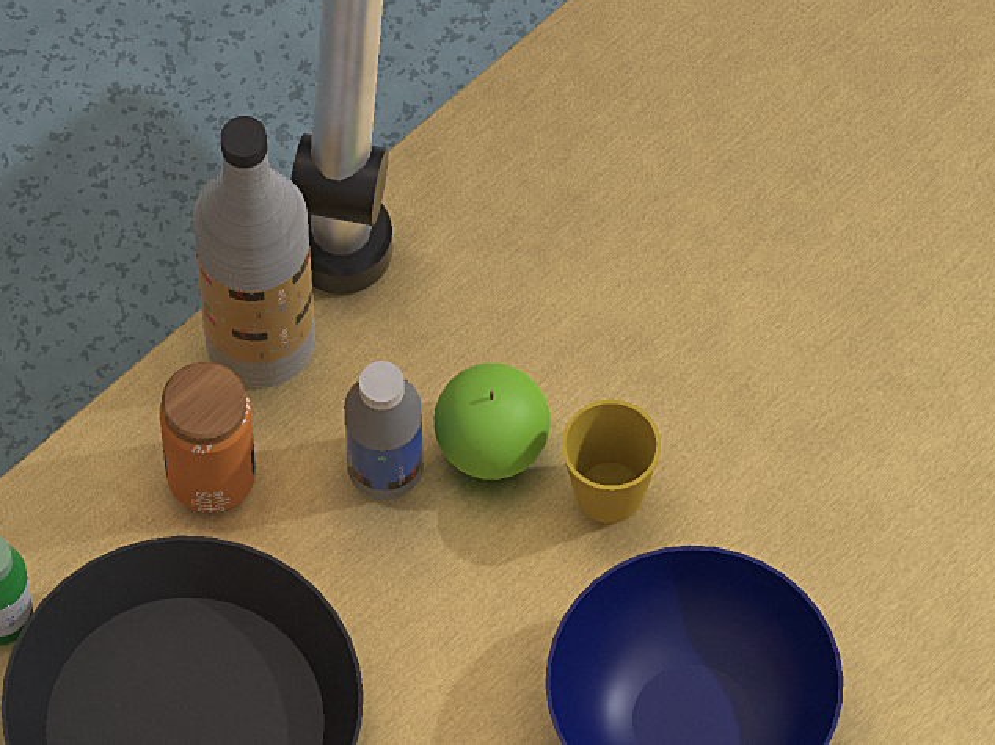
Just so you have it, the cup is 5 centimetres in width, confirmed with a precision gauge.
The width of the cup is 5 centimetres.
